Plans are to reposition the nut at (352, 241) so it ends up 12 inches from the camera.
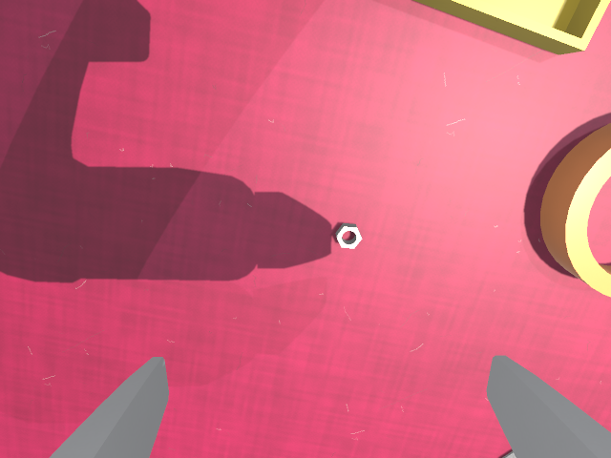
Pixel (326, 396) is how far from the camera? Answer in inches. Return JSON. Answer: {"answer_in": 10.7}
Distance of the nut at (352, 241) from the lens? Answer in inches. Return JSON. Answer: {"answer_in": 9.1}
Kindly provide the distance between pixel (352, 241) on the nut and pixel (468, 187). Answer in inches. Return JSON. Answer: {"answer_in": 2.8}
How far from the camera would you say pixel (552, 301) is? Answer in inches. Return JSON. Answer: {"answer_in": 9.6}
